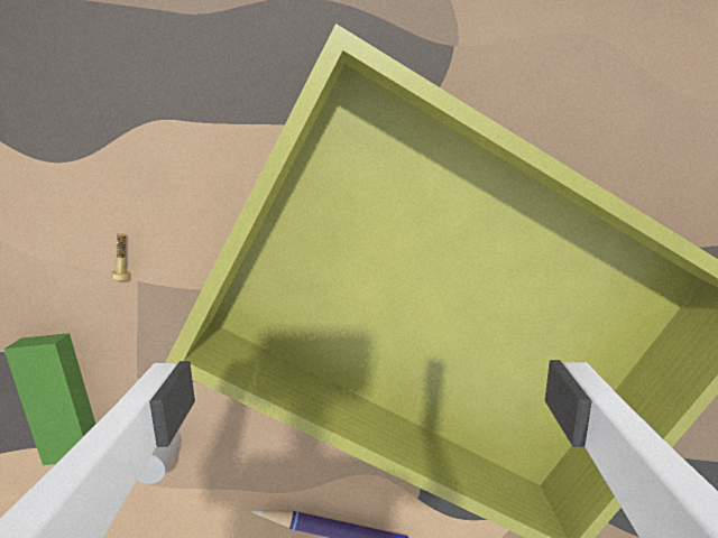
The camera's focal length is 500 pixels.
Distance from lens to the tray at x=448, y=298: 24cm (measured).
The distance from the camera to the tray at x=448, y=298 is 24cm.
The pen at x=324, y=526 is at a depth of 27cm.
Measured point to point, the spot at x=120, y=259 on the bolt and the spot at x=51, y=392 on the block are 8cm apart.
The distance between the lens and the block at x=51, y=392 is 24cm.
